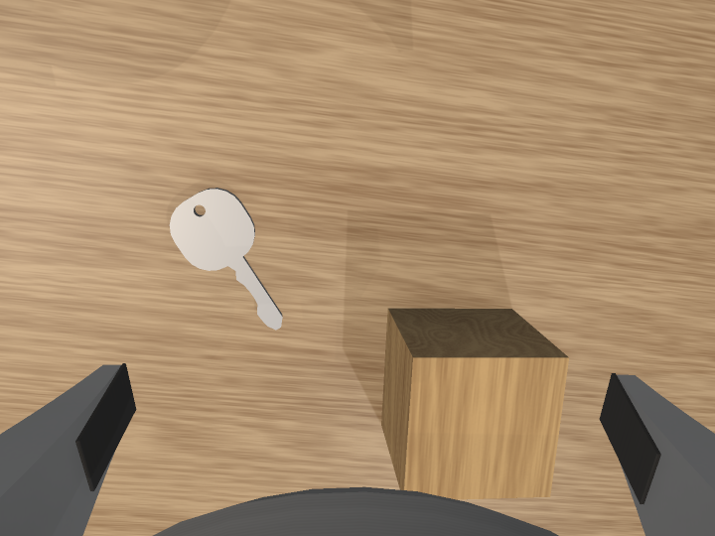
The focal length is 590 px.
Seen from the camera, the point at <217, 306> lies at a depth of 21.2 centimeters.
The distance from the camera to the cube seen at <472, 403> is 17.9 centimeters.
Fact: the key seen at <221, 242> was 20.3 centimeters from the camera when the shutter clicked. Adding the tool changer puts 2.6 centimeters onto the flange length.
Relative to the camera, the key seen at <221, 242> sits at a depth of 20.3 centimeters.
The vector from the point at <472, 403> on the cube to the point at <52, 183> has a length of 15.4 centimeters.
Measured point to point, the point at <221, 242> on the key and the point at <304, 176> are 3.7 centimeters apart.
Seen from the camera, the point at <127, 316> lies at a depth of 21 centimeters.
